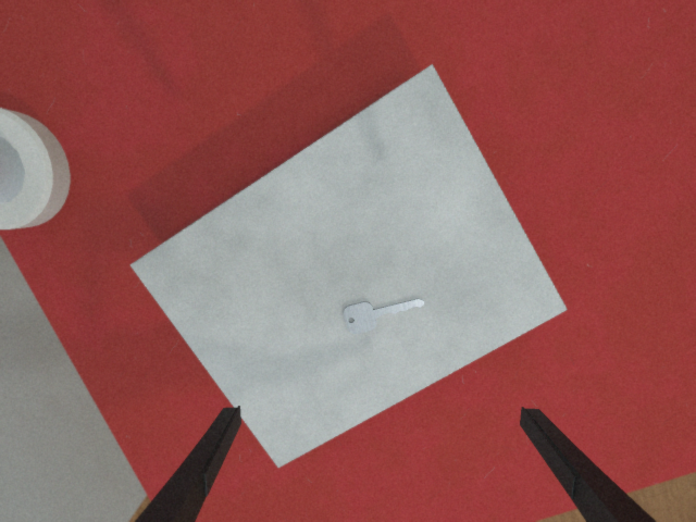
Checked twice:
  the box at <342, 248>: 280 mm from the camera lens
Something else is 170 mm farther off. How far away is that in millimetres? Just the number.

450

